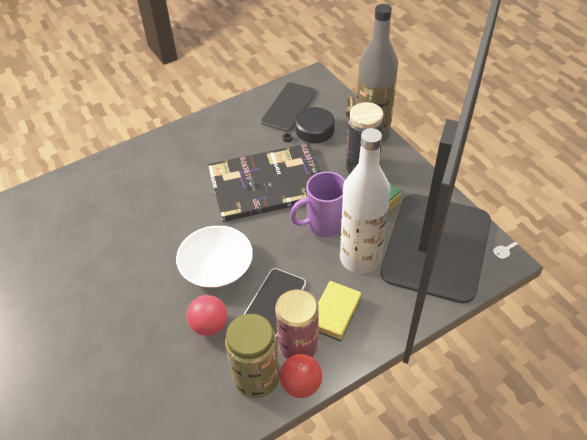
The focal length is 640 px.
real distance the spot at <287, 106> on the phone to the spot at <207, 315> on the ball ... 588 millimetres
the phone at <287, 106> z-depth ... 1439 millimetres
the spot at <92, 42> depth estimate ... 3052 millimetres
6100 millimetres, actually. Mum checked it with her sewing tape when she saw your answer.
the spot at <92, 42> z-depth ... 6100 millimetres
